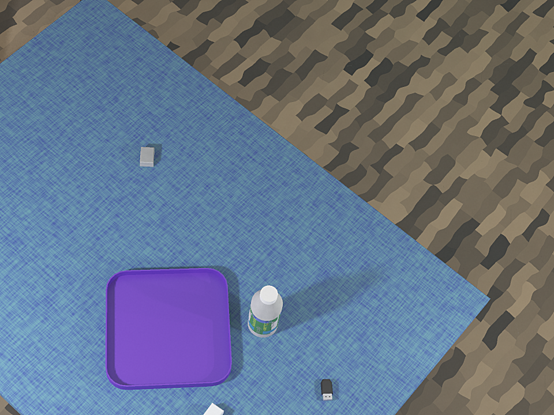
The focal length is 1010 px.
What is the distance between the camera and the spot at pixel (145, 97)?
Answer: 2.06 m
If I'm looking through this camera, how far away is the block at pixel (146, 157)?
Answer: 1.98 m
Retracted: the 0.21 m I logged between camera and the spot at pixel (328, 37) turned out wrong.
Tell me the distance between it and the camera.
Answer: 3.23 m
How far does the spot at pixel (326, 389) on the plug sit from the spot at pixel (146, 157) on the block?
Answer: 0.57 m
